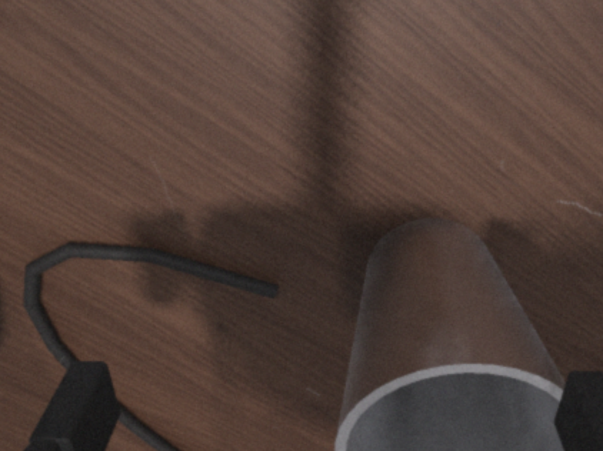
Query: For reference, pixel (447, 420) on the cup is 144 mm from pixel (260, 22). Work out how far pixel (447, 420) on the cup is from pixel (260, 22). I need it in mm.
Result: 144
